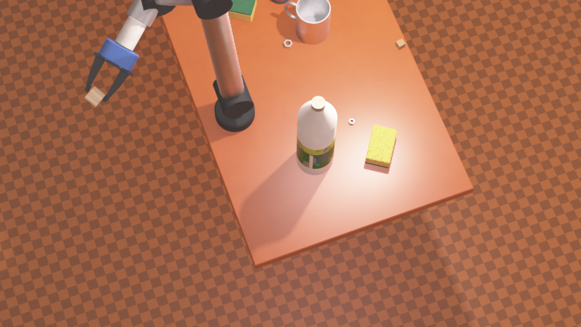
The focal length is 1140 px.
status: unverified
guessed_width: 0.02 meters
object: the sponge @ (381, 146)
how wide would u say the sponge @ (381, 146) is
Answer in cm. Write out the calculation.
Distance from the camera ≈ 270.4 cm
Edges: (369, 143), (392, 149)
Span in pixels = √((392 − 369)² + (149 − 143)²) = 24 px
True span = distance from the camera × span in pixels / focal length = 270.4 × 24 / 1140 = 5.7 cm
